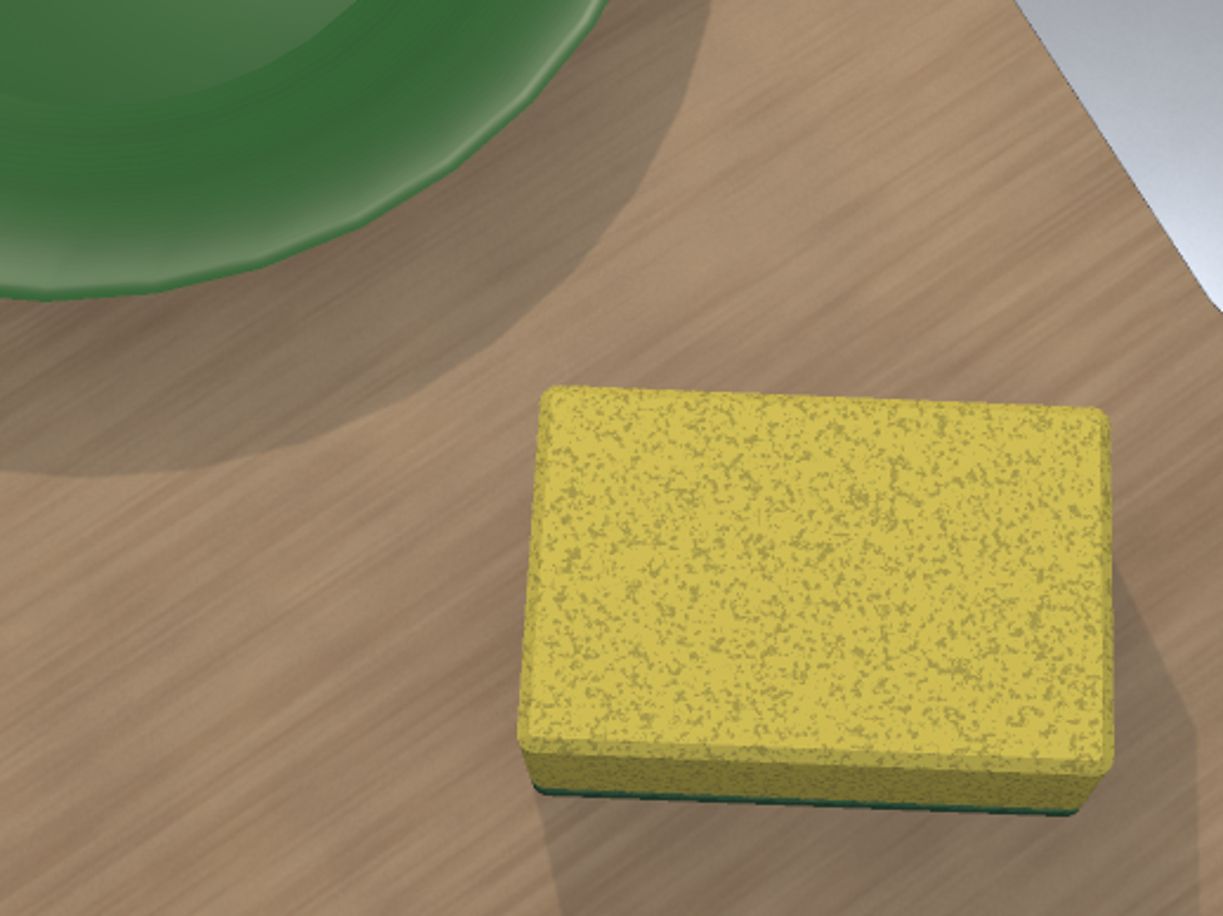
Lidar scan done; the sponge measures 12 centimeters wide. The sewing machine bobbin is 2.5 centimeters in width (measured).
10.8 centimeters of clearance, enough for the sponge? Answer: Nope
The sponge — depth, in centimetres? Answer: Approx. 53.7 centimeters
